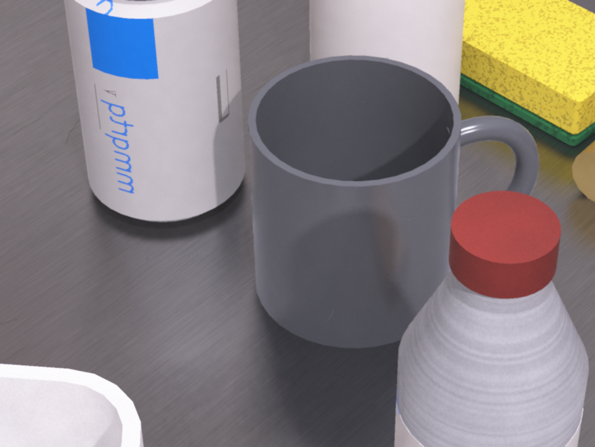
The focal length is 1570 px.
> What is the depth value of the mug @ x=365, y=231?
roughly 59 centimetres
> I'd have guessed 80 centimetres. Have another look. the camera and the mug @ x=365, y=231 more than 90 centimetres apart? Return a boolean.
false
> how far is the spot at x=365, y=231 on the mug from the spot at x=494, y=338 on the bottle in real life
roughly 16 centimetres
